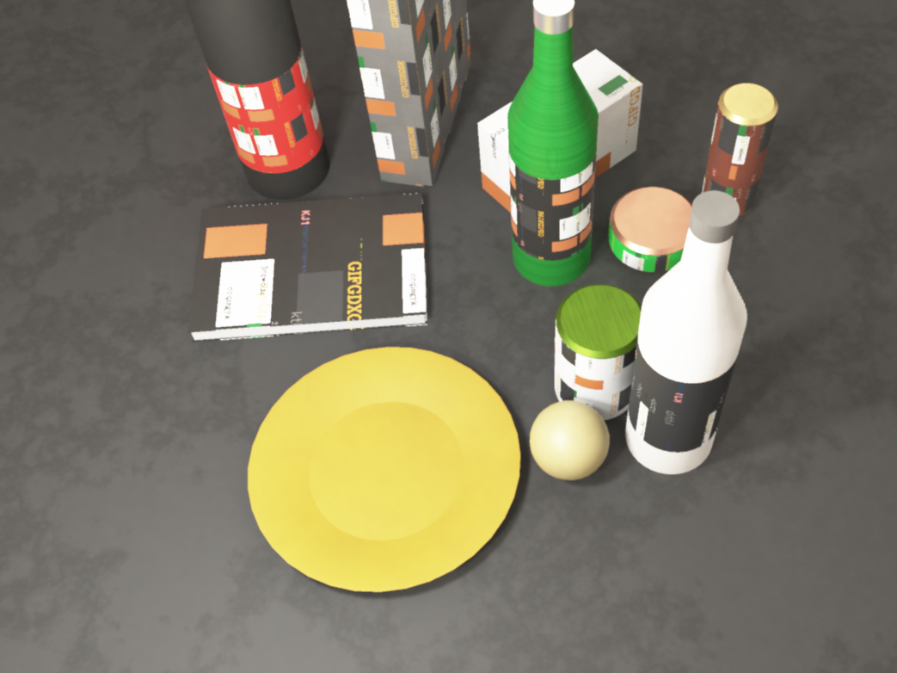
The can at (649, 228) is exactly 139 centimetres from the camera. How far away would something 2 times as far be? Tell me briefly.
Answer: That would be 278 centimetres.
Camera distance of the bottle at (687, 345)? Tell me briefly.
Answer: It's 103 centimetres away.
